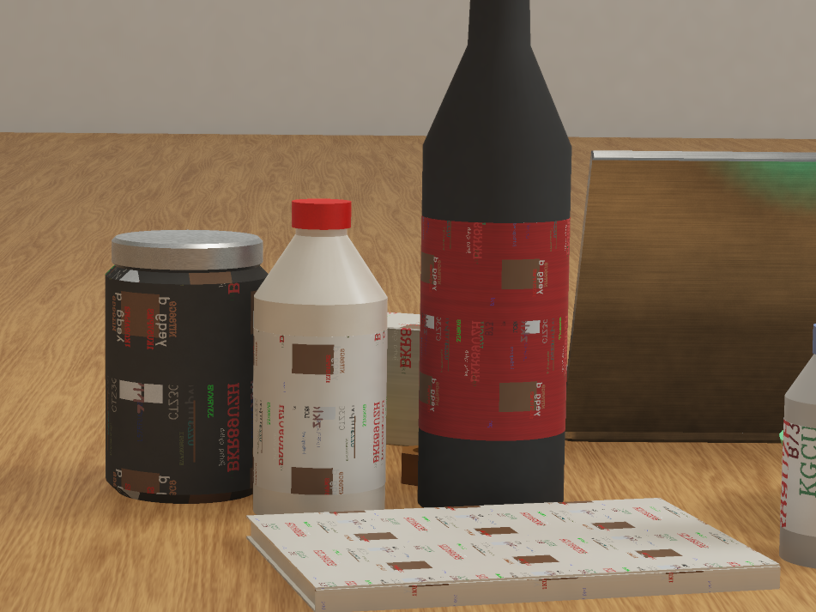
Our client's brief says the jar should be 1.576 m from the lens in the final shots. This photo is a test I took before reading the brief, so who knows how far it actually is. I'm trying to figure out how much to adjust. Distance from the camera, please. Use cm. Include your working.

Physical span ≈ 7.7 cm
Endpoints: (105, 366), (252, 366)
Span in the image = 252 - 105 = 147 px
Focal length ≈ 2390 px
Distance from the camera = focal length · physical span / span in the image = 2390 · 7.7 / 147 = 125.2 cm
